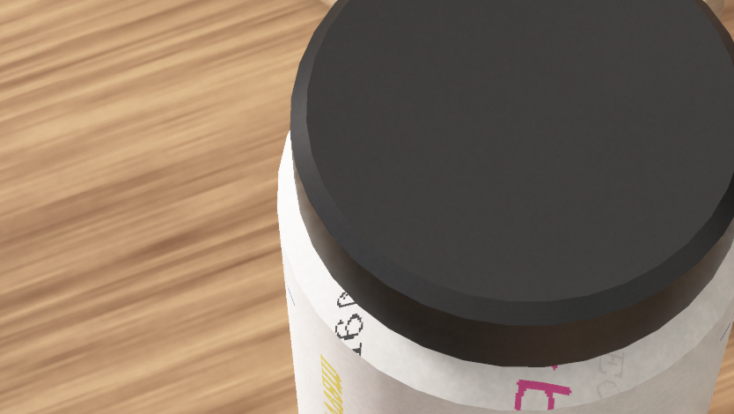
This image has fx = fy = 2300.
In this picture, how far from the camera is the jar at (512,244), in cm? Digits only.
26
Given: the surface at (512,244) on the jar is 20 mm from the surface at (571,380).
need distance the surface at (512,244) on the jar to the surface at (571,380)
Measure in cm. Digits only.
2
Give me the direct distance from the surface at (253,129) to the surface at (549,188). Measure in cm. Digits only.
15.6
